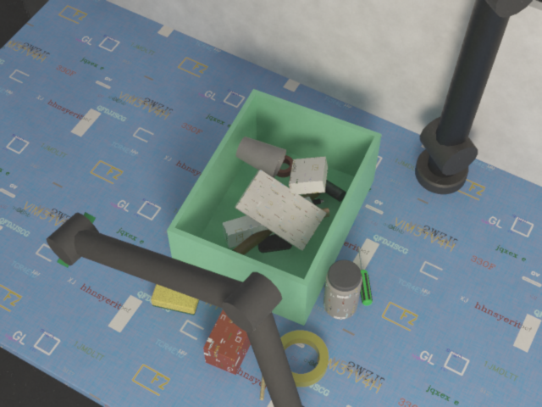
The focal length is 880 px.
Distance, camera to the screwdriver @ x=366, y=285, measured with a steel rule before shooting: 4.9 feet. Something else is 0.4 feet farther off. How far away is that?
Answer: 5.3 feet.
